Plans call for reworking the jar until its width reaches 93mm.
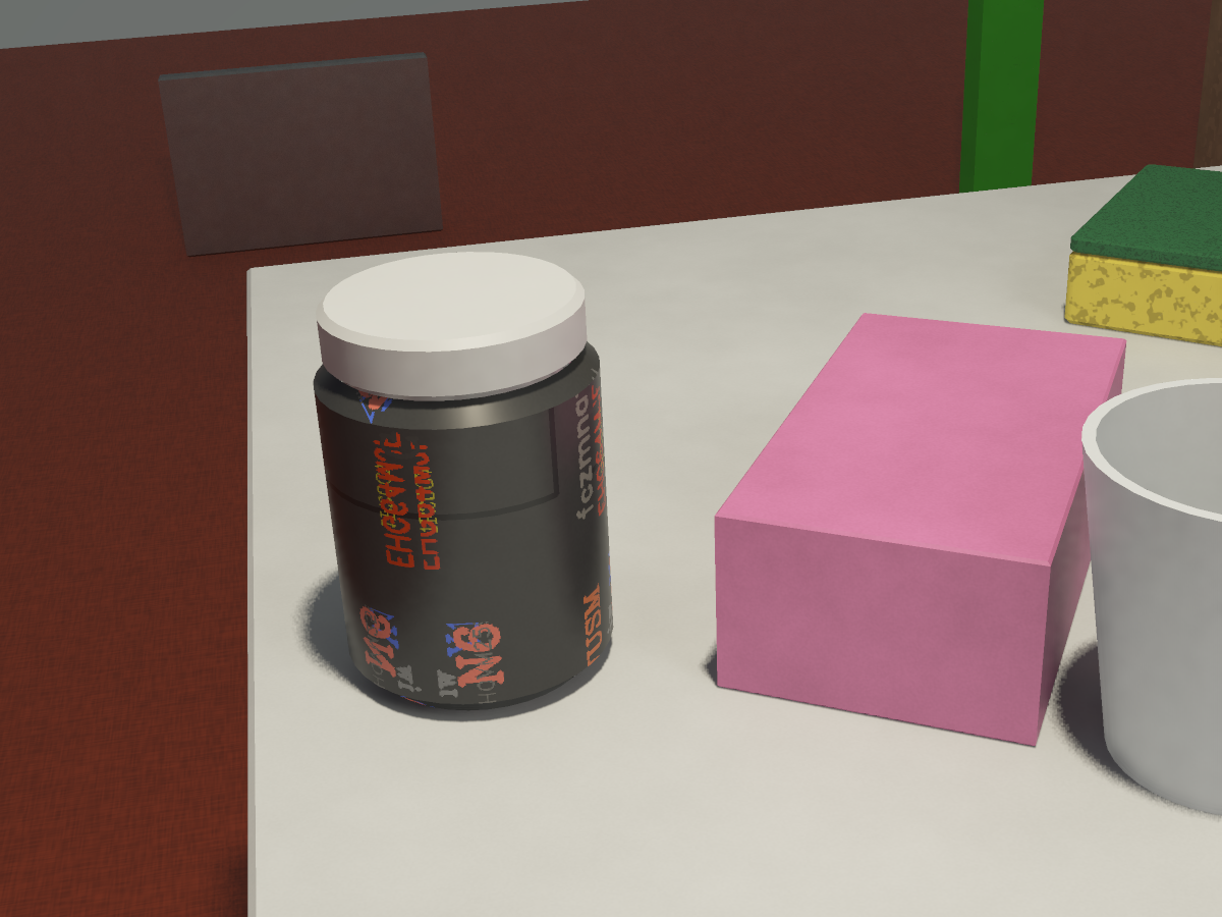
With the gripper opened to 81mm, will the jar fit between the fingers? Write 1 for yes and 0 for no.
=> 1
